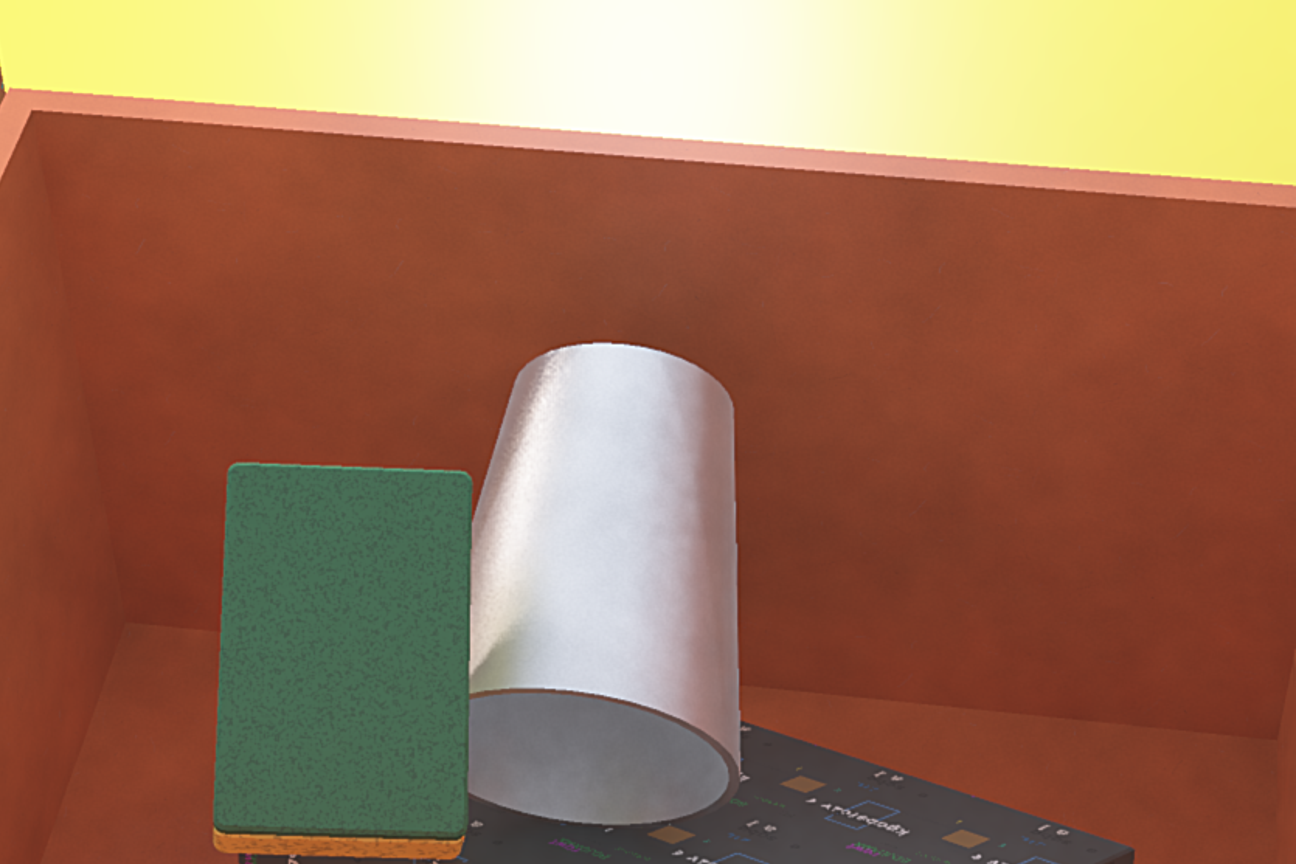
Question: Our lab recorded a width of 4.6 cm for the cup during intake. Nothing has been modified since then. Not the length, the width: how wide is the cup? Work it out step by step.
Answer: Actual size ~ 4.6 cm (as stated)
There's nothing to calculate: the width is 4.6 cm.
